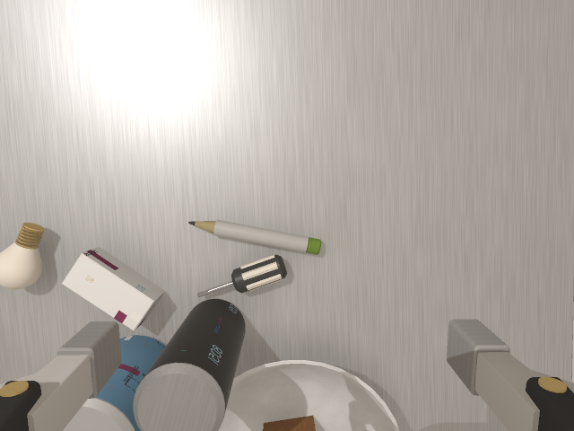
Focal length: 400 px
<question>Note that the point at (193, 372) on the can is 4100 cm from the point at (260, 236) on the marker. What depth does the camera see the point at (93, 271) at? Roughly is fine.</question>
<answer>32 cm</answer>
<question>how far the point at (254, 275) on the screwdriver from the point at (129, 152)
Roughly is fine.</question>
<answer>15 cm</answer>
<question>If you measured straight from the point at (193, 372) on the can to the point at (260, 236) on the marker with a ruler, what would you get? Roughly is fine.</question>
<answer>Roughly 14 cm. The 4100 cm figure must have the wrong number or unit.</answer>
